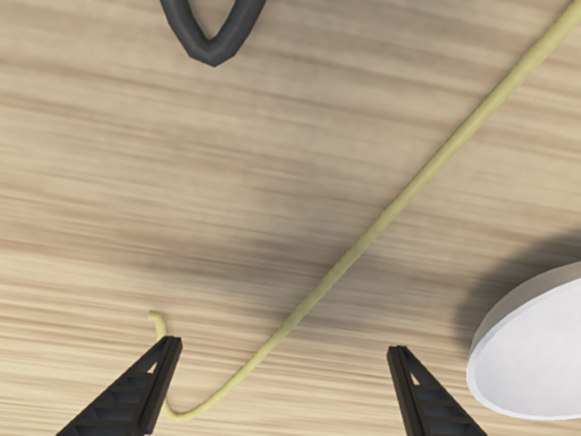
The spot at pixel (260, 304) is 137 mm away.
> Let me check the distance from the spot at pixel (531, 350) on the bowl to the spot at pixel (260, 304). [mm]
119
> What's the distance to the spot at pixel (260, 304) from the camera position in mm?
137
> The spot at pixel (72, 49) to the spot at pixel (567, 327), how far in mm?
198
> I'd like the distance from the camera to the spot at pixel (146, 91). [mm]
92
